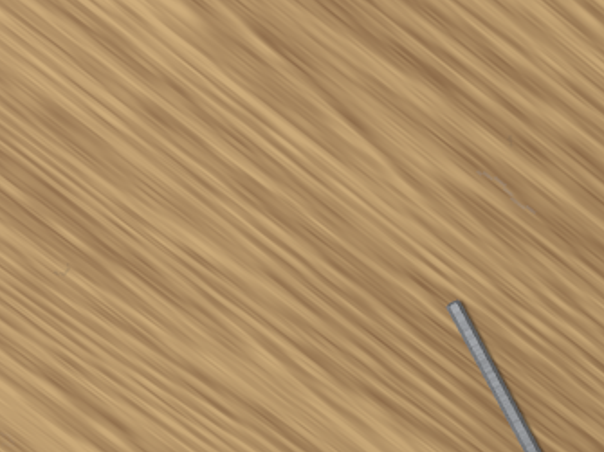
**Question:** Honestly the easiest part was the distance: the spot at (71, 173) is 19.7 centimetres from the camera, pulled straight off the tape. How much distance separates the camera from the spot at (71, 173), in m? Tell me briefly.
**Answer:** 0.197 m, going by the figure you gave.

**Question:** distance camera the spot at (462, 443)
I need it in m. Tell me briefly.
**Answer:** 0.201 m from the camera.

